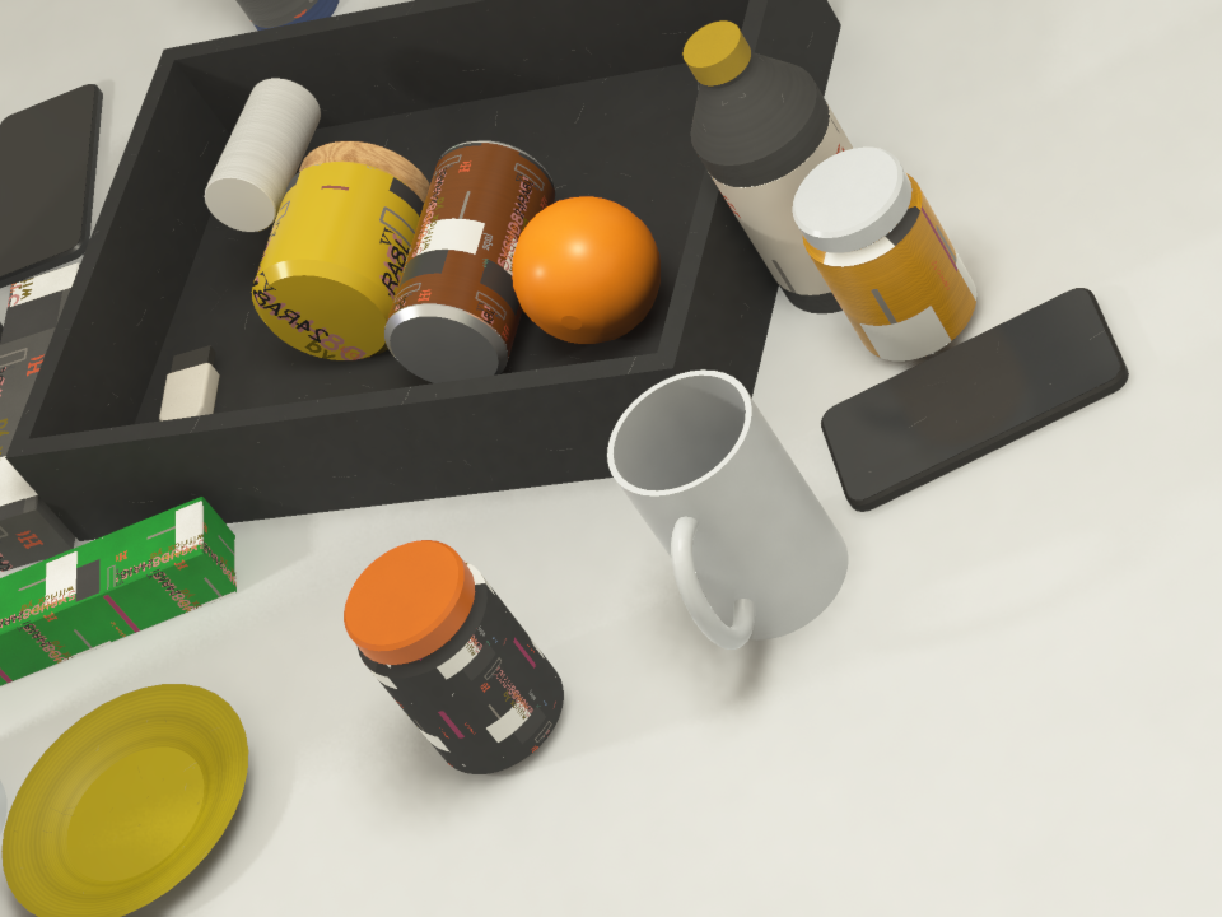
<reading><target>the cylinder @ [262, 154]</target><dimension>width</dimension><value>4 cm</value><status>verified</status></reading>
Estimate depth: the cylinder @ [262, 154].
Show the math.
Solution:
Physical size ≈ 4.0 cm (your figure)
Endpoints: (229, 139), (295, 170)
Size in the image = √((295 − 229)² + (170 − 139)²) = 73 px
Focal length ≈ 3620 px
Distance from the camera = focal length × physical size / size in the image = 3620 × 4.0 / 73 = 198.4 cm
